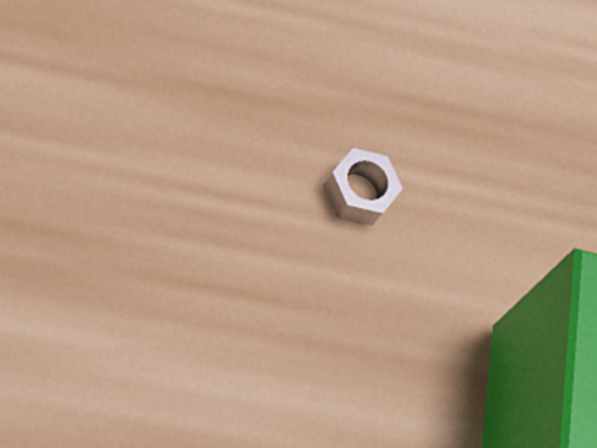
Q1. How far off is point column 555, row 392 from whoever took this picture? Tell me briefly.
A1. Around 0.305 m.

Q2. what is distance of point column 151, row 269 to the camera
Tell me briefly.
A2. Close to 0.324 m.

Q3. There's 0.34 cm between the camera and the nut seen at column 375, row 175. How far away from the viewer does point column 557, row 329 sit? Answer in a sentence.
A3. It's about 0.31 m away.

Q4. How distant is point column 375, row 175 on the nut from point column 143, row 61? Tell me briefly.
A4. Around 0.039 m.

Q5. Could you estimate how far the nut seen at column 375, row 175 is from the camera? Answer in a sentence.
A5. Roughly 0.34 m. The 0.34 cm figure must have the wrong number or unit.

